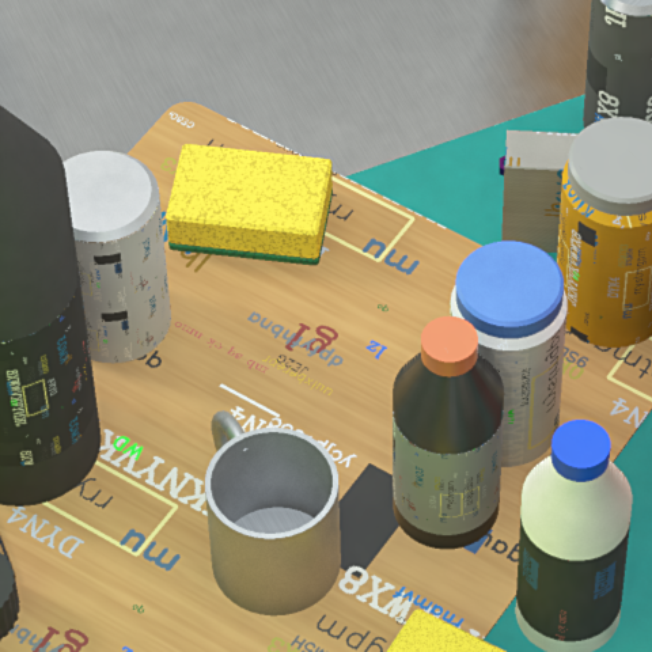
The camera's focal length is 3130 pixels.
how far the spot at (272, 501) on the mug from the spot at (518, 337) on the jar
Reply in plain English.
My estimate is 0.18 m.
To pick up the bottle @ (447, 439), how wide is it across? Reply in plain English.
Close to 0.06 m.
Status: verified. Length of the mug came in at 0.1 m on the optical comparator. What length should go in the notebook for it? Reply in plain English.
0.1 m end to end.
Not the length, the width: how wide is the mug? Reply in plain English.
0.07 m wide.
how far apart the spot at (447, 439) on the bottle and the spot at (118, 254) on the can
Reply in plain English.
0.21 m
